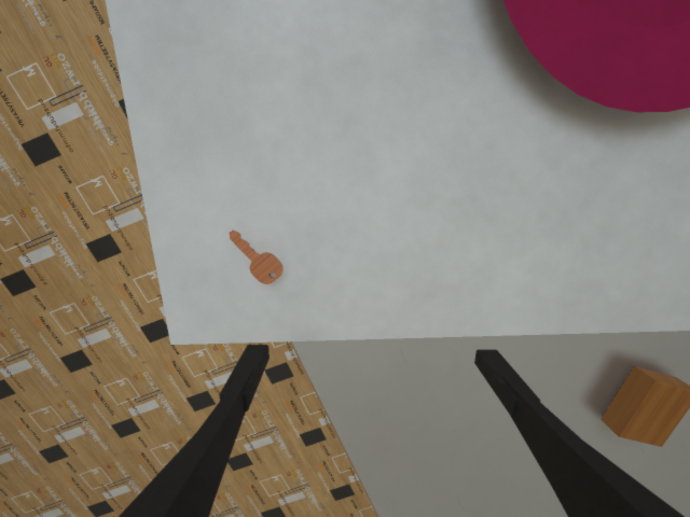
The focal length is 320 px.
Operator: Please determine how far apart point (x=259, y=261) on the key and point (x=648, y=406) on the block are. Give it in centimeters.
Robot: The Euclidean distance from point (x=259, y=261) on the key to point (x=648, y=406) on the block measures 28.4cm.
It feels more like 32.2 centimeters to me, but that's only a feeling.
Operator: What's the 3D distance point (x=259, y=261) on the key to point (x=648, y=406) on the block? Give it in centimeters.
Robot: Taking depth into account, point (x=259, y=261) on the key and point (x=648, y=406) on the block are 28.4cm apart.
